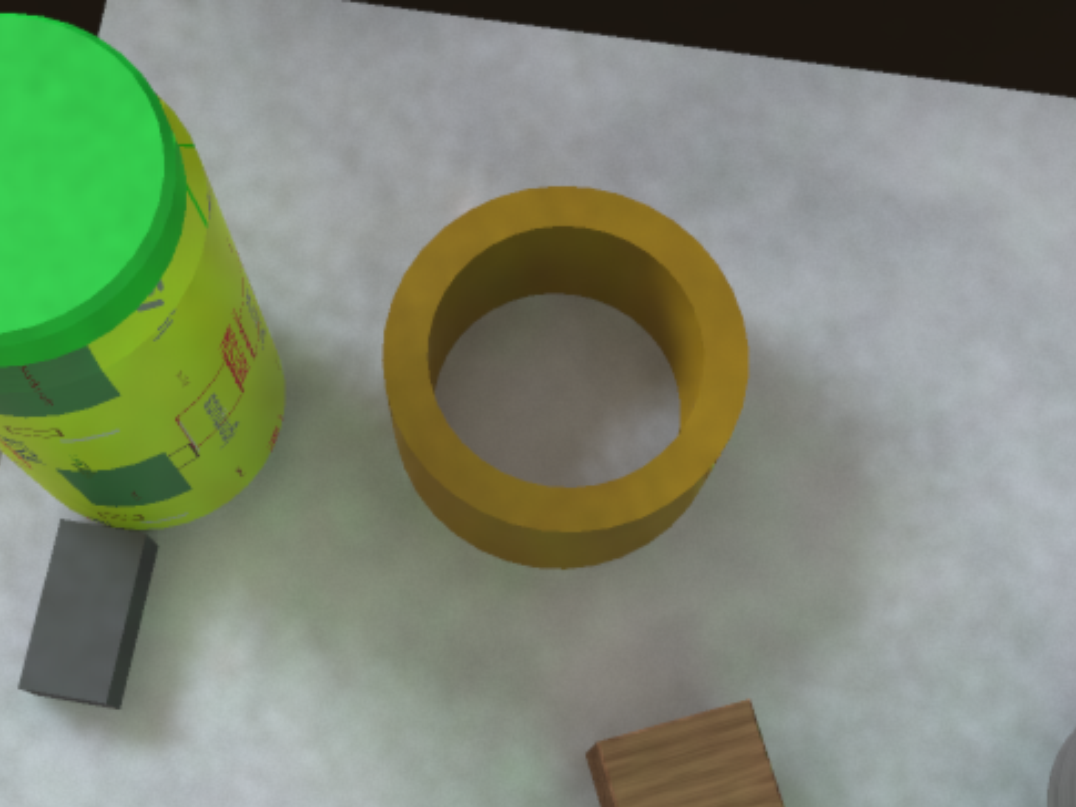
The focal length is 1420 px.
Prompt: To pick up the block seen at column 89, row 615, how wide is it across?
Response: roughly 0.028 m

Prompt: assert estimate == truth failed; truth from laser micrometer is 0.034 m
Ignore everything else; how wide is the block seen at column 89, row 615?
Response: 0.034 m

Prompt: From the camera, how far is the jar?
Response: roughly 0.342 m

